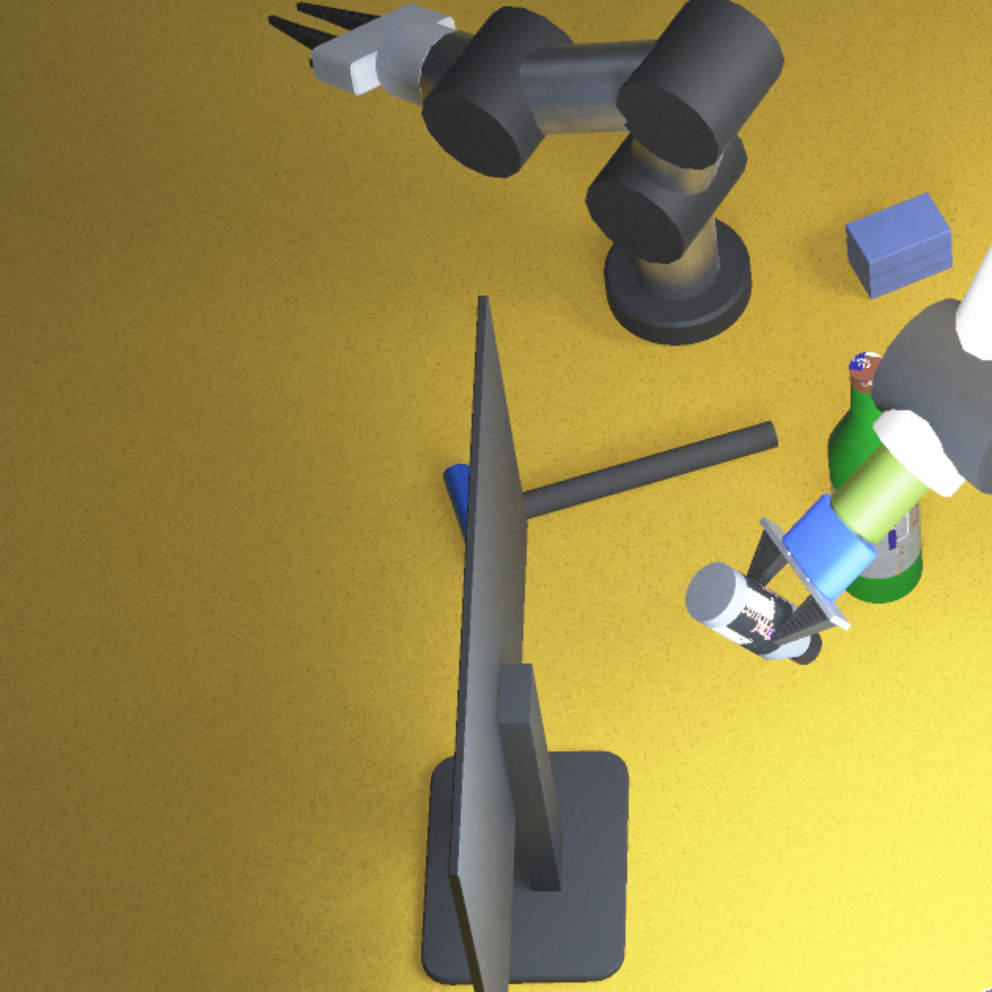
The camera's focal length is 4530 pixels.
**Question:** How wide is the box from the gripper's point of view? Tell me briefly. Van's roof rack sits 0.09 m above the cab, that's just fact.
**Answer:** About 0.09 m.

